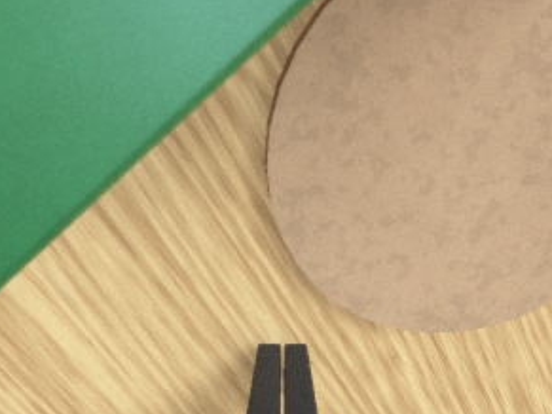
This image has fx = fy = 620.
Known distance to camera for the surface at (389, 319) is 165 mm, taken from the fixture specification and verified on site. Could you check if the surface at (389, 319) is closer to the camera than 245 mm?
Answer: Yes
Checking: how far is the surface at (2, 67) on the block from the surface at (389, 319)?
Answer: Approximately 122 mm
